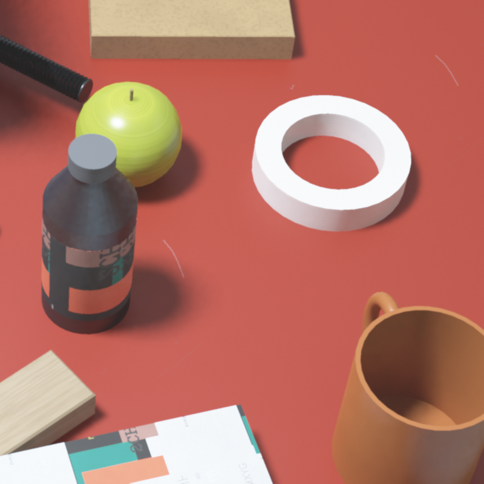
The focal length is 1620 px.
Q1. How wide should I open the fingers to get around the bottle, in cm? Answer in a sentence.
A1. The span of the bottle from edge to edge is 5.9 centimeters.

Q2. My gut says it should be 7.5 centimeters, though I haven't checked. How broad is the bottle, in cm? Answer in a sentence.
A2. The physical width of the bottle comes out to 5.9 centimeters.

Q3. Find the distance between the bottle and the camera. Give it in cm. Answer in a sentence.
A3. The depth at the bottle is 102 centimeters.

